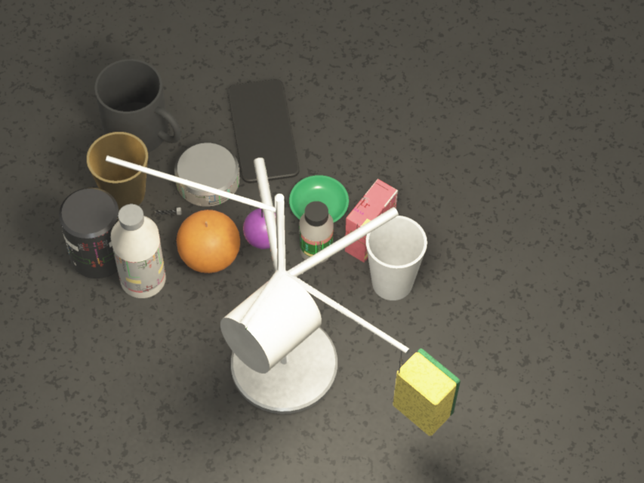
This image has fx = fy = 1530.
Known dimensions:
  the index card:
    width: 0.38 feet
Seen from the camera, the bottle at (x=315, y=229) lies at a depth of 6.3 feet.
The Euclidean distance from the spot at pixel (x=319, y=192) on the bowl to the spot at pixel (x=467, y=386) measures 1.1 feet.
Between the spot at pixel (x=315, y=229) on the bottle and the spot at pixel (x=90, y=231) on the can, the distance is 0.9 feet.
